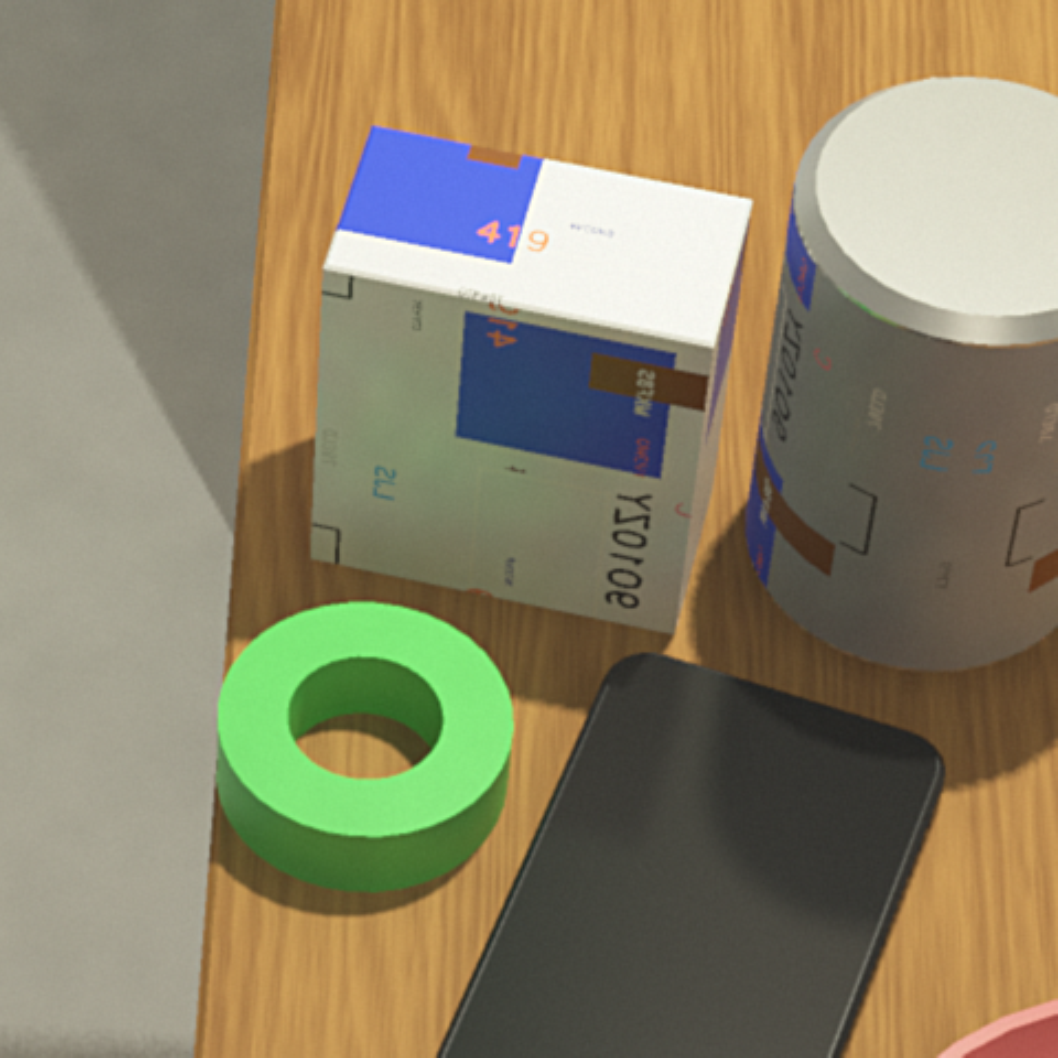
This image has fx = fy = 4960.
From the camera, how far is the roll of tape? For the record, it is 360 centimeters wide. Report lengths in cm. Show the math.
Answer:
360 centimeters can't be right, so I'll go by the picture.
Real size ≈ 5.9 cm
Opposite edges: (217, 748), (510, 748)
Size in pixels = 510 − 217 = 293 px
Depth = focal length × real size / size in pixels = 4960 × 5.9 / 293 = 99.9 cm
